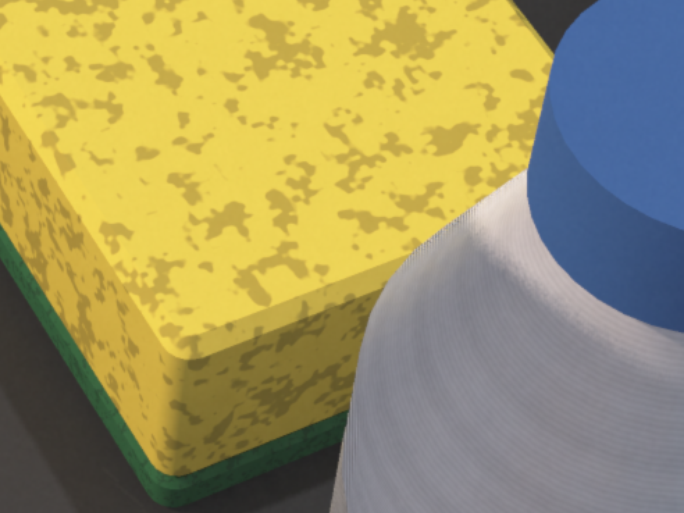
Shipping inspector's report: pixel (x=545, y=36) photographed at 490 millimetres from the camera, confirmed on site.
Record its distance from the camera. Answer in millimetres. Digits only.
490
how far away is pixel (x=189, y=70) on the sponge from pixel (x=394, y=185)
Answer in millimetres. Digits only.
33
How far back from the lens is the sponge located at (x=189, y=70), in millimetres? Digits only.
428
